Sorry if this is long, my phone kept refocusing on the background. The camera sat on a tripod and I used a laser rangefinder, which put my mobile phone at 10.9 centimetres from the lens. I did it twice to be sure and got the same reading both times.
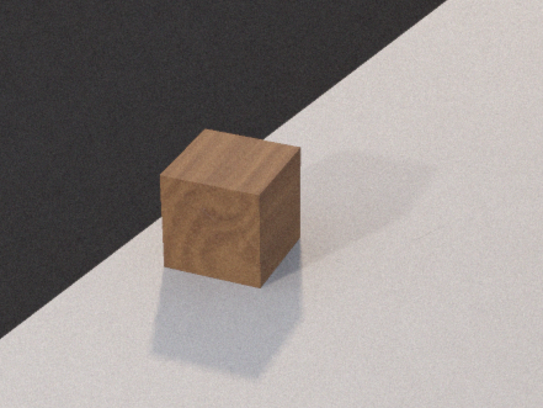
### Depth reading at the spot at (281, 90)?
110.6 centimetres

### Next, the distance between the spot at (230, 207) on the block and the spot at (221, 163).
1.8 centimetres

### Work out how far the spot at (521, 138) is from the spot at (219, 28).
42.8 centimetres

